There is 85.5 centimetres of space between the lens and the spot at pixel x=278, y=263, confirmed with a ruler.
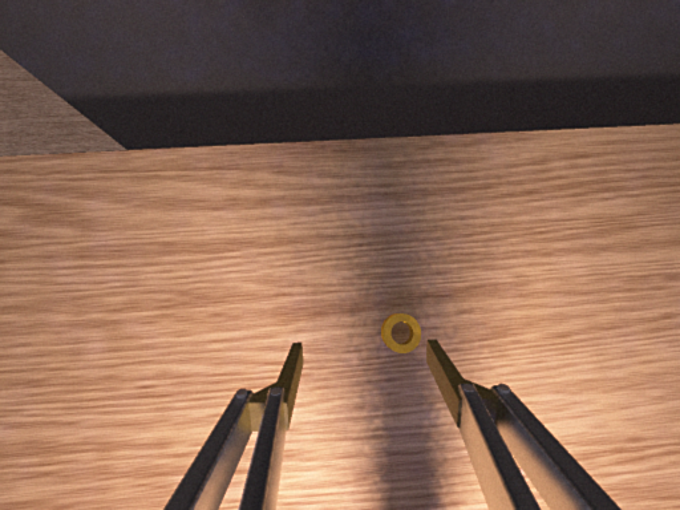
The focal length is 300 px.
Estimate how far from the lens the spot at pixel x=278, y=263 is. 85.5 centimetres from the camera.
